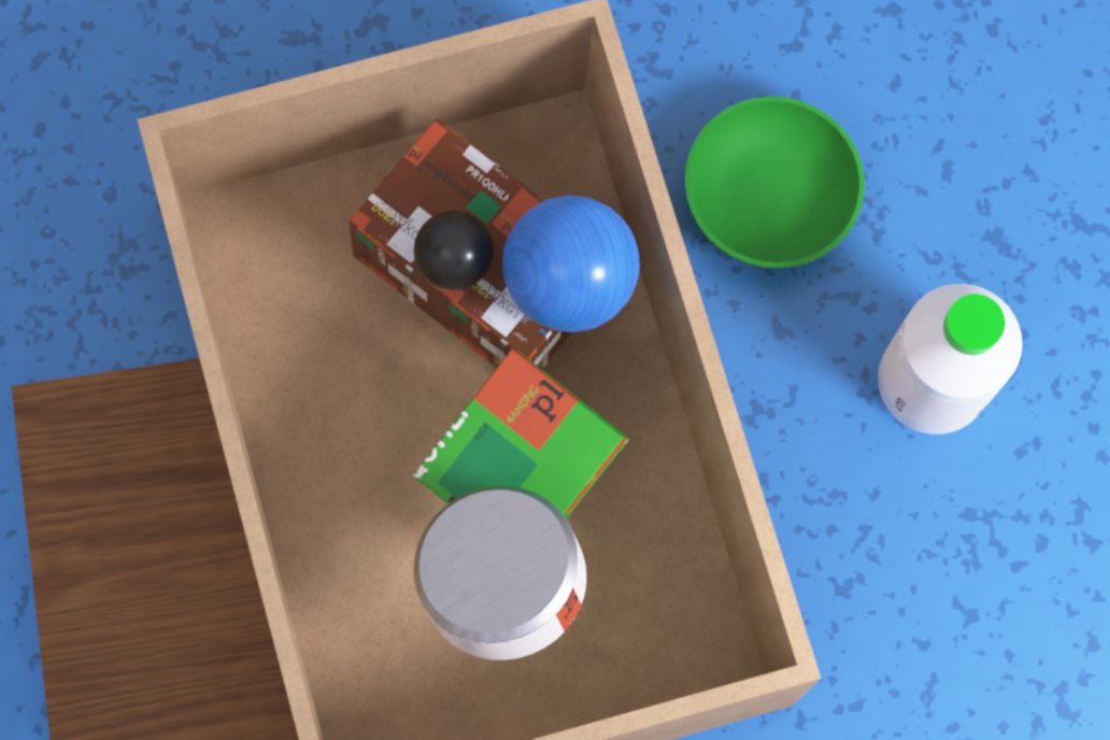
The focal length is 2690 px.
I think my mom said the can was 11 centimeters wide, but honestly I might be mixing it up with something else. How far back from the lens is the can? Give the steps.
True size ≈ 8.4 cm
Edges: (425, 610), (574, 536)
Size in the image = √((574 − 425)² + (610 − 536)²) = 166 px
Distance from the camera = focal length × true size ÷ size in the image = 2690 × 8.4 ÷ 166 = 136.1 cm
